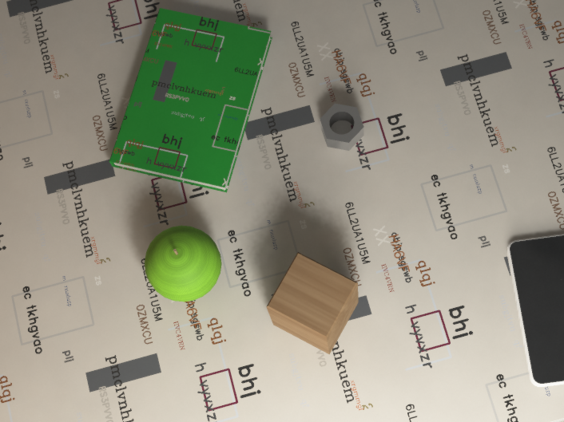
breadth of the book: 12.2 cm.
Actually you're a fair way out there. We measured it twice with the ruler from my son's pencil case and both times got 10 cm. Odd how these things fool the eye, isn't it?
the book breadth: 10 cm.
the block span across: 5.9 cm.
